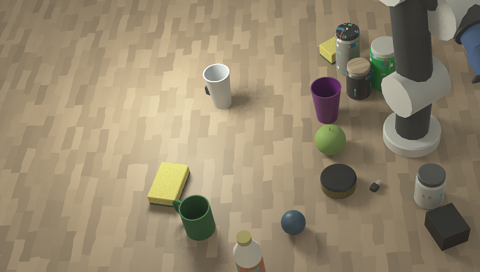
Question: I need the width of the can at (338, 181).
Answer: 0.08 metres

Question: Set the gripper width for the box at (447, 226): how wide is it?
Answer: 0.08 metres

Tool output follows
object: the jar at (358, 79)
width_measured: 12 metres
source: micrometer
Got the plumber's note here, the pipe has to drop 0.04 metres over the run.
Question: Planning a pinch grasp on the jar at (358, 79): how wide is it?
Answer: Roughly 0.06 metres. The 12 metres figure must have the wrong number or unit.

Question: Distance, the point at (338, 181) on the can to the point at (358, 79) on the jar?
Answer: 0.3 metres

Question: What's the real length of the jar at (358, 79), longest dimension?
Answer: 0.11 metres

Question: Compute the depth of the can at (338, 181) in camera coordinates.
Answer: 1.53 metres

